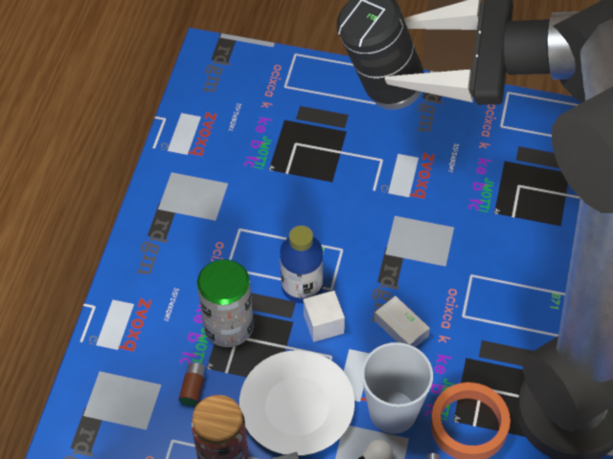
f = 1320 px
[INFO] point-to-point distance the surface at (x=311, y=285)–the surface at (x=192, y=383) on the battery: 0.2 m.
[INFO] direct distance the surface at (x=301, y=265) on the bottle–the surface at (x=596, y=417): 0.41 m.
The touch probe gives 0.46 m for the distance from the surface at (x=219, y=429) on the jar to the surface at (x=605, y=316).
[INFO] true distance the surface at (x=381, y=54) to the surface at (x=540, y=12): 1.48 m.
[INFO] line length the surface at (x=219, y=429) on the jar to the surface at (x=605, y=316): 0.46 m.
